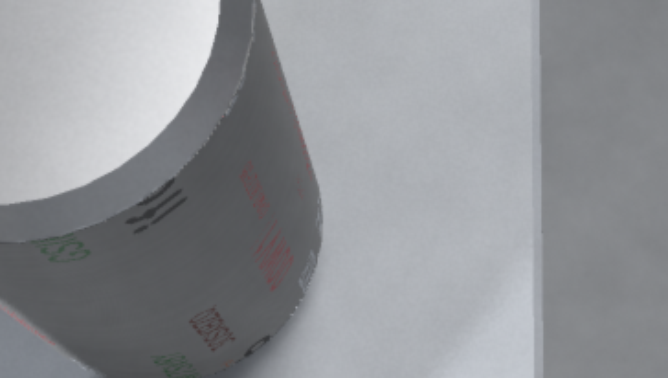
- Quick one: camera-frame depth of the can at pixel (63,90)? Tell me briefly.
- Looks like 220 mm.
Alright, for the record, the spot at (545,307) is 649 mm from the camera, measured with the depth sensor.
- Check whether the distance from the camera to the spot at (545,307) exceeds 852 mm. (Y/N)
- N
